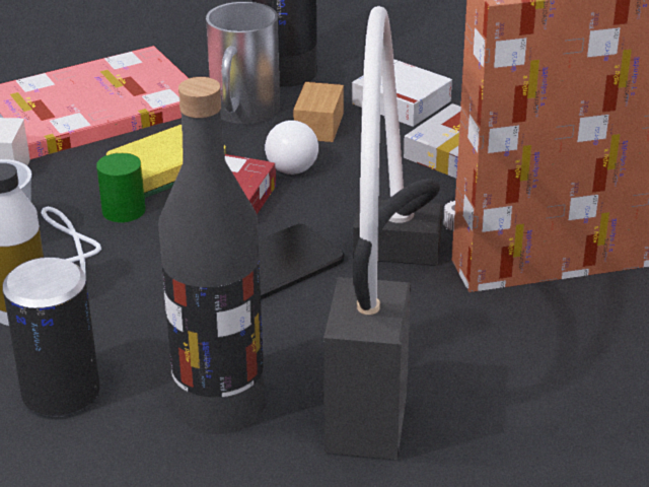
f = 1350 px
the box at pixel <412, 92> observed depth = 153.4 cm
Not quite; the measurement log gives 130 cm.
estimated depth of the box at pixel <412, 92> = 130 cm
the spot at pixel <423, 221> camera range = 109.8 cm
